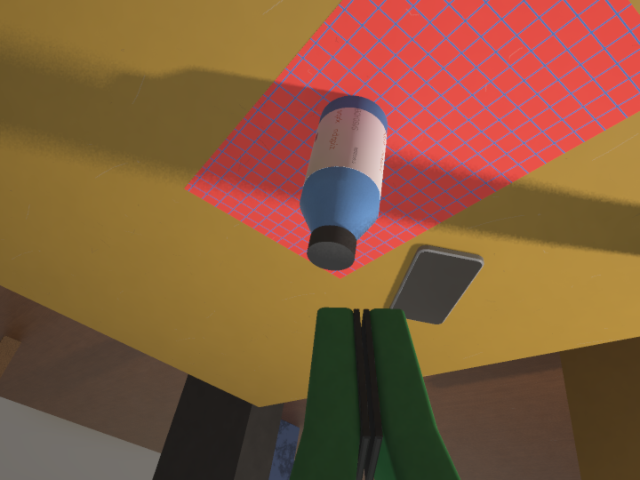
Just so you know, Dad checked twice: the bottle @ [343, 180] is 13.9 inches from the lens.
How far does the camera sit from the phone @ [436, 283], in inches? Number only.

24

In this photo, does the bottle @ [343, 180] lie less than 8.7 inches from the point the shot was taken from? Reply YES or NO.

NO

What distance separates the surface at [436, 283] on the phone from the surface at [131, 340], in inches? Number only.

25.3

